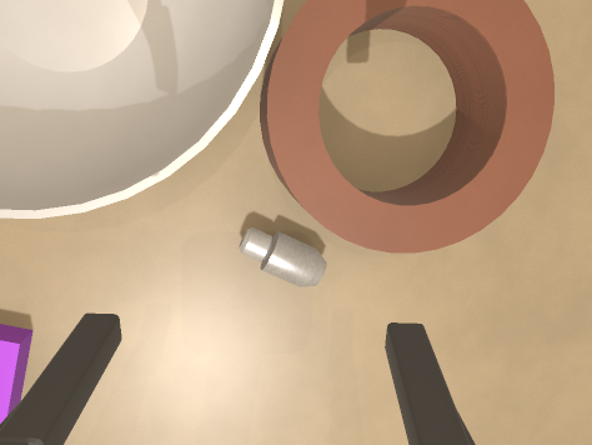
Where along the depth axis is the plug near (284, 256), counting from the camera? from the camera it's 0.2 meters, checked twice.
0.2 meters
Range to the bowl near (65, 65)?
about 0.191 meters
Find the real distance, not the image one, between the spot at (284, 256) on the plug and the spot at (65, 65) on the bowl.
about 0.106 meters
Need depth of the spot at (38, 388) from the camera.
about 0.082 meters
